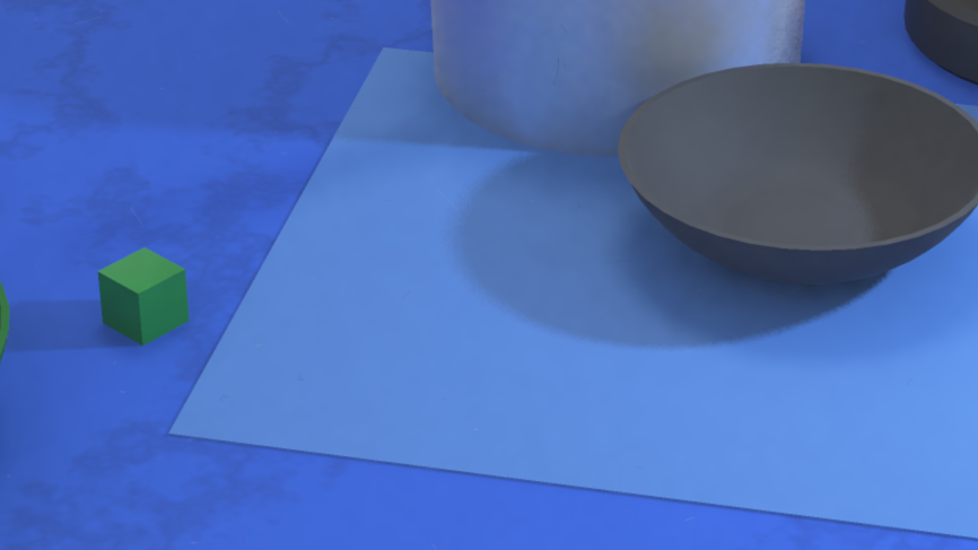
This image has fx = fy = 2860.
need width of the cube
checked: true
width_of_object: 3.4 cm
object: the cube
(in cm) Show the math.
Real span = 3.4 cm, as given
Answer: 3.4 cm
